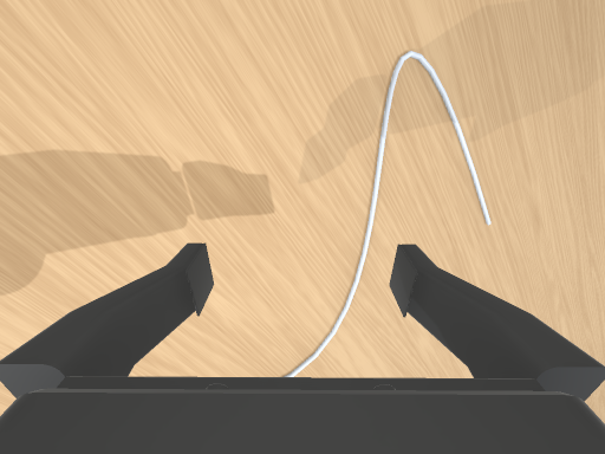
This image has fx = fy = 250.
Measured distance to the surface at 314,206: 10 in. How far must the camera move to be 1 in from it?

That comes to 9 in.

